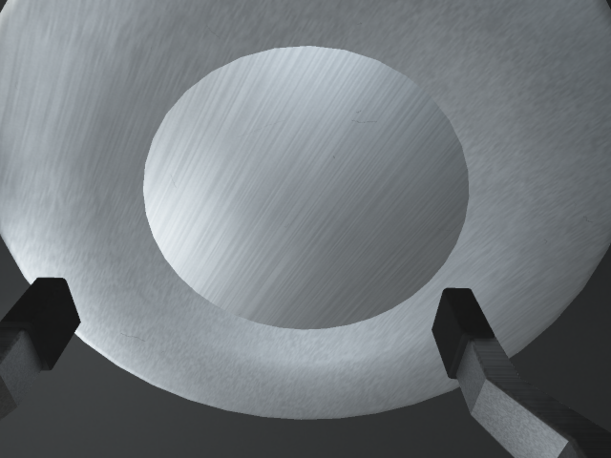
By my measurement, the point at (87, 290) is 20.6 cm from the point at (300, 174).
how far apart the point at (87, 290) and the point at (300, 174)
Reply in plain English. It's 20.6 cm.
